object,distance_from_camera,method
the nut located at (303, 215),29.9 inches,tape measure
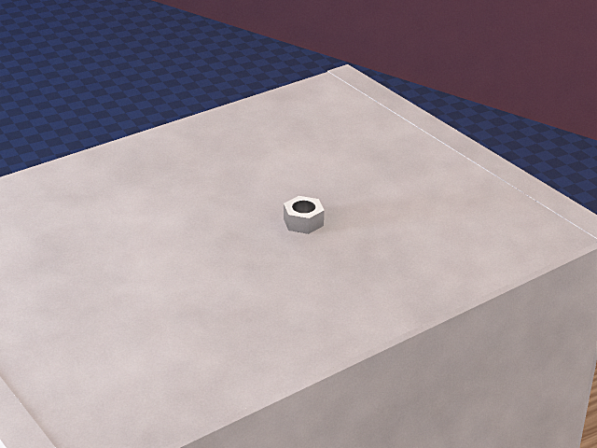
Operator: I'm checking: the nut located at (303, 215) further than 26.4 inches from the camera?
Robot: Yes
